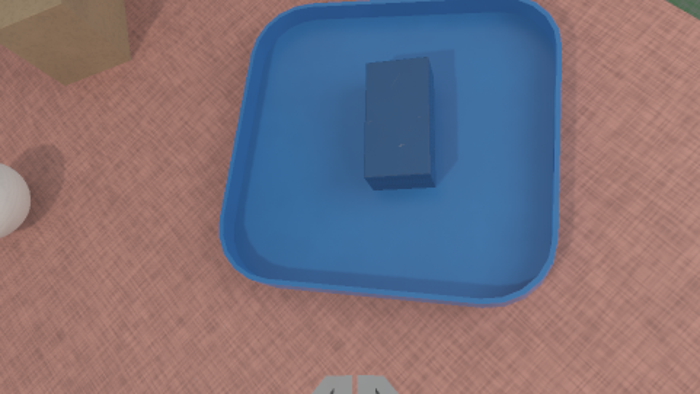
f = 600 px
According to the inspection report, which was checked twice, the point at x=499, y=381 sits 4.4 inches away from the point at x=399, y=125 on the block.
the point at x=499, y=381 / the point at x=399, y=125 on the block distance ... 4.4 inches.
